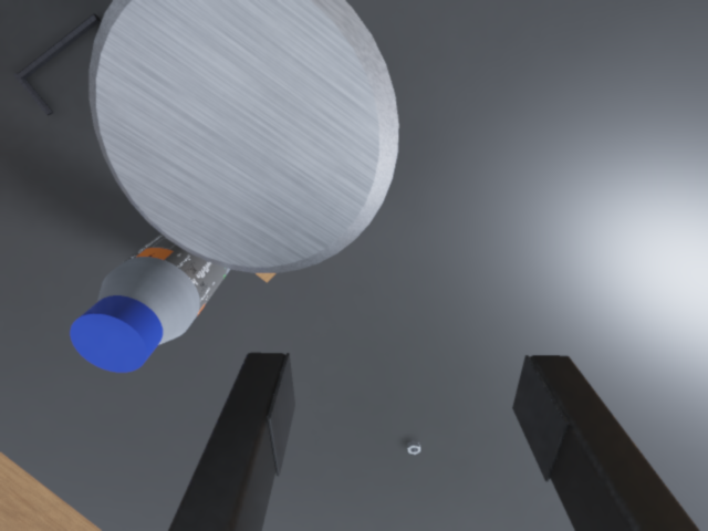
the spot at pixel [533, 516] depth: 34.4cm
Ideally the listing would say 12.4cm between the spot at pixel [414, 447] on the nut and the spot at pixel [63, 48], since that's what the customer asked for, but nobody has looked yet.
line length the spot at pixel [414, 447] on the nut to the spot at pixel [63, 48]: 34.5cm
